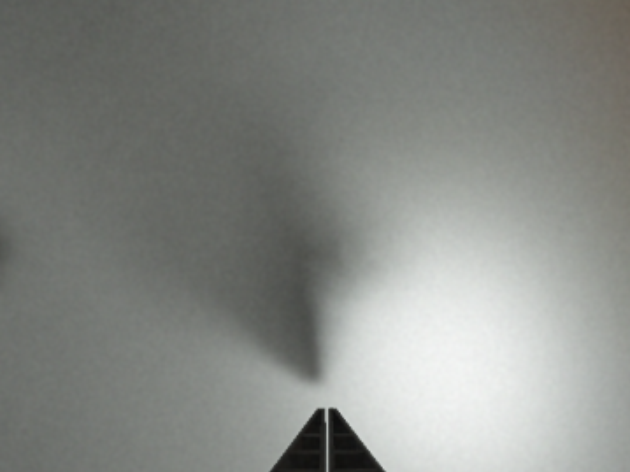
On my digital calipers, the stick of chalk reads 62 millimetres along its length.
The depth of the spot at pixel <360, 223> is 132 millimetres.
